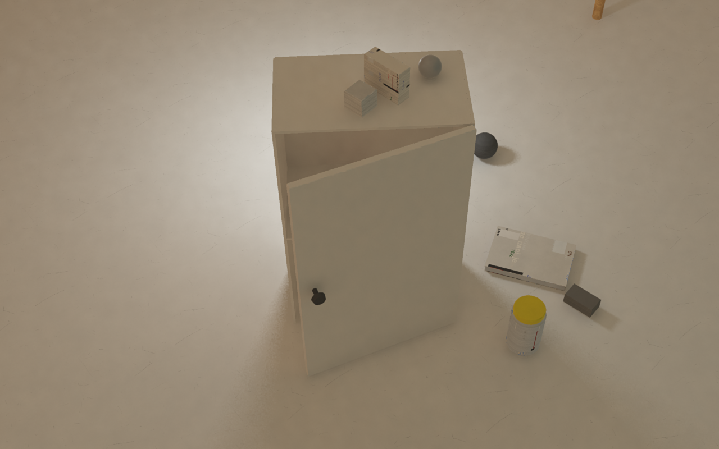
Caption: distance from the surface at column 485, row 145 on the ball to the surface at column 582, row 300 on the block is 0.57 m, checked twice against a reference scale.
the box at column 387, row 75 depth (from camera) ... 1.94 m
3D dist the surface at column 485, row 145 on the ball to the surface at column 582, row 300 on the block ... 0.57 m
